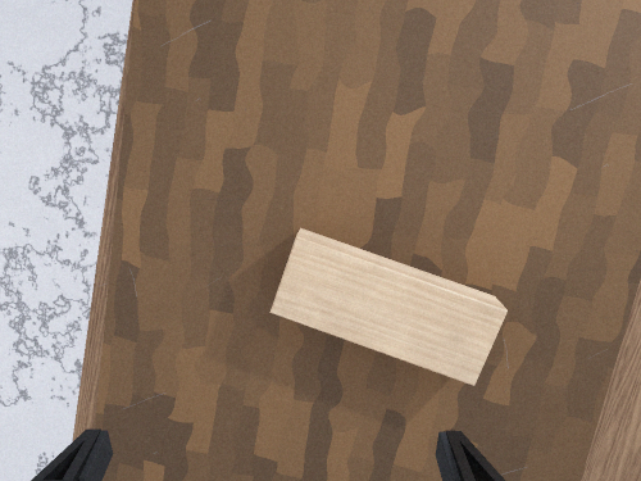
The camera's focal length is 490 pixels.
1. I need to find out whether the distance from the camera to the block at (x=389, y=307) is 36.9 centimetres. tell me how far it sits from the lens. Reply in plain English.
Looks like 31.3 centimetres.
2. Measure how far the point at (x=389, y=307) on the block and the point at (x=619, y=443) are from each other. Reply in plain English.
About 19.8 centimetres, straight-line.
